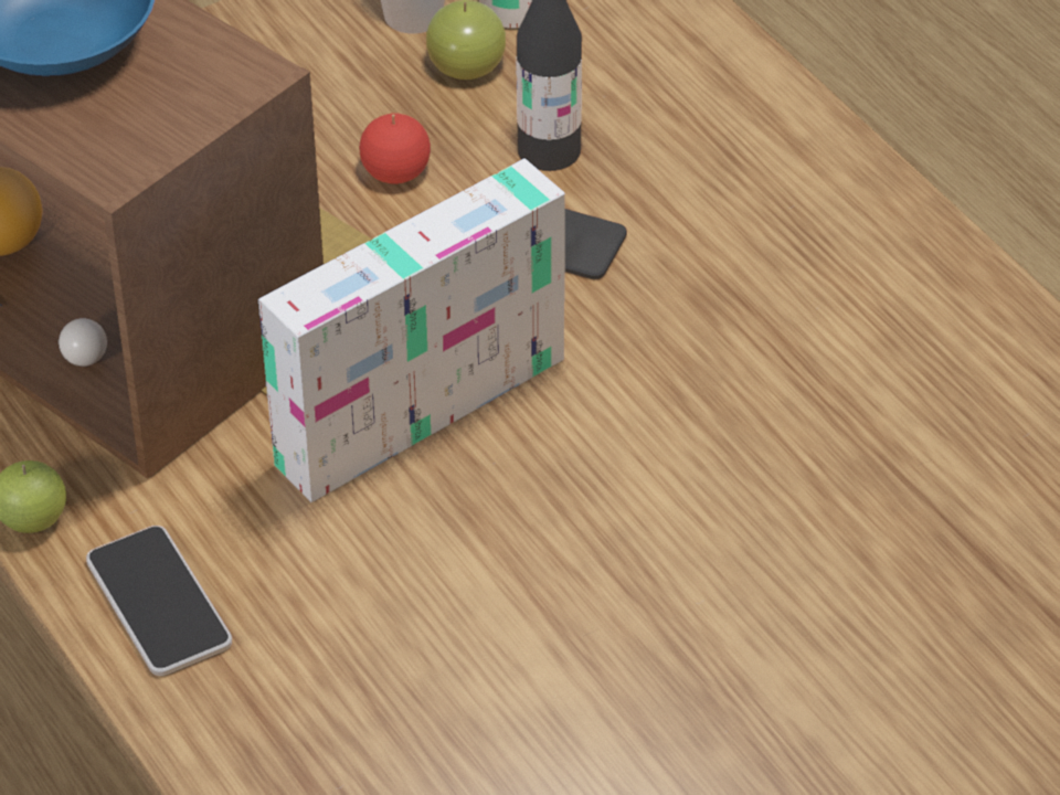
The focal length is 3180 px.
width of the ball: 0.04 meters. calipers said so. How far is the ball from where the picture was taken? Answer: 2.76 meters
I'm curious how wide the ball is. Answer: 0.04 meters
